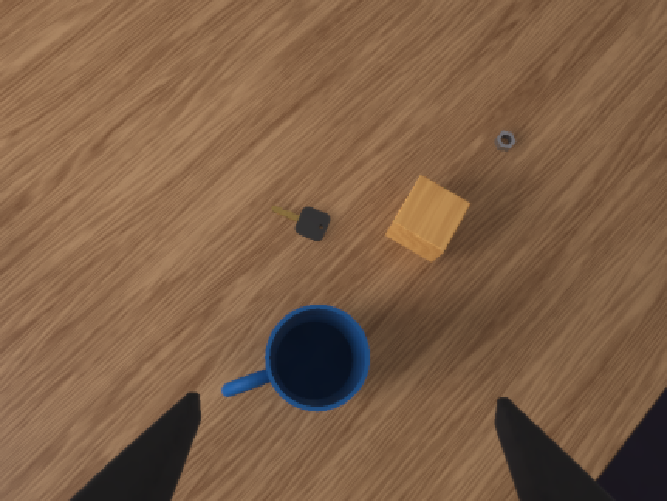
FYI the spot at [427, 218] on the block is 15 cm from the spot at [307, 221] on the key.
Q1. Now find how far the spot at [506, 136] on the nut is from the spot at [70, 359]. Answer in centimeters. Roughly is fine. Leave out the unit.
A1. 60

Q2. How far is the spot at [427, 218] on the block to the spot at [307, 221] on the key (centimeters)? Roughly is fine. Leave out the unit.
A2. 15

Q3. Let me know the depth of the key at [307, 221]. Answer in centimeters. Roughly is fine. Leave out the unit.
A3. 70

